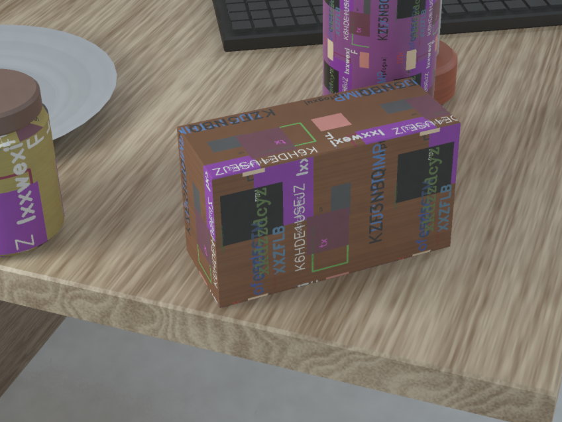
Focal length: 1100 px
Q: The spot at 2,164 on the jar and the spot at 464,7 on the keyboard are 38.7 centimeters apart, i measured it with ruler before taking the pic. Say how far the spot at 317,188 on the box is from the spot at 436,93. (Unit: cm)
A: 19.4 centimeters
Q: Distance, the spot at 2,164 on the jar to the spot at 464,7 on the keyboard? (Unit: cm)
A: 38.7 centimeters
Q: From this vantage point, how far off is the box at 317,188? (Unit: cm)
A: 51.3 centimeters
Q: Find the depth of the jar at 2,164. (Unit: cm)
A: 53.2 centimeters
